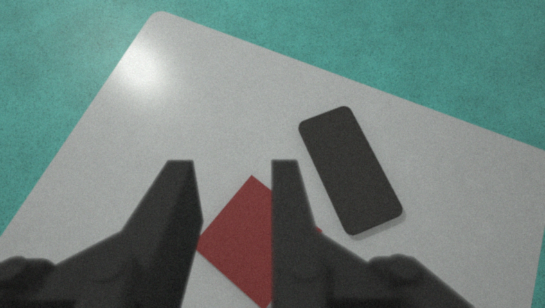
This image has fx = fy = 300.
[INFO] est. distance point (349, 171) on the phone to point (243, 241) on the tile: 15 cm
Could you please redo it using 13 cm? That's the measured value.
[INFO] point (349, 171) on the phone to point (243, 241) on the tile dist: 13 cm
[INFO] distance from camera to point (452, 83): 36 cm
